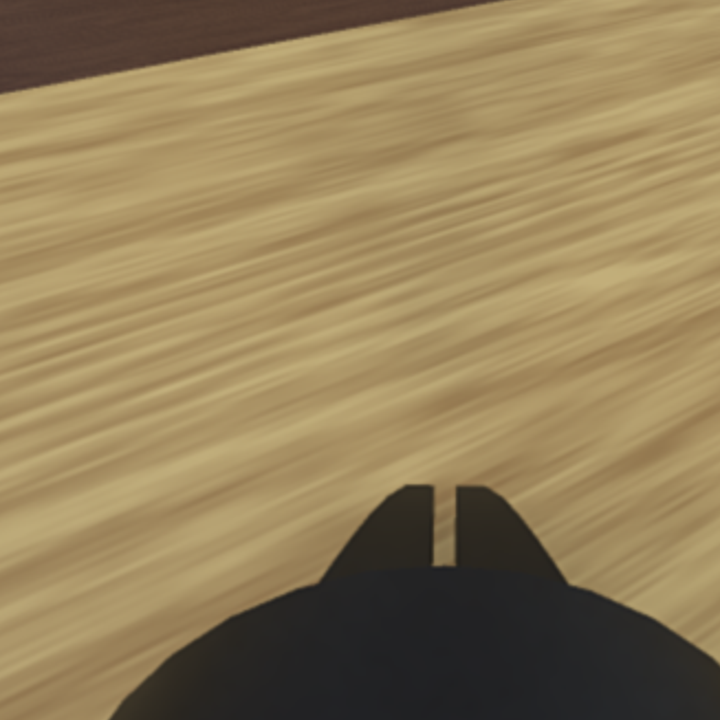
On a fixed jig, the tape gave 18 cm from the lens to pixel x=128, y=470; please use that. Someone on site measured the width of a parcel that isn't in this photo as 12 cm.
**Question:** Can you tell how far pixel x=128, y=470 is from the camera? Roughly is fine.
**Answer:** 18 cm.

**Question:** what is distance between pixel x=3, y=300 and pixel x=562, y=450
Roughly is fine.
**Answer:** Approximately 16 cm.

